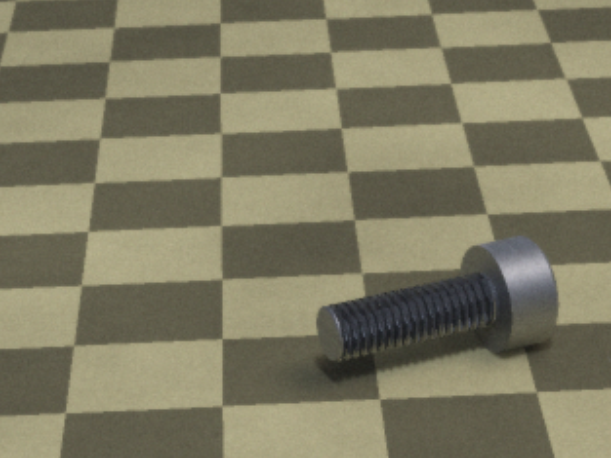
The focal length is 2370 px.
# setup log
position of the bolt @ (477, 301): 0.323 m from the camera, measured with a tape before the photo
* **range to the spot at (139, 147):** 0.409 m
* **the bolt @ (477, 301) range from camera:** 0.323 m
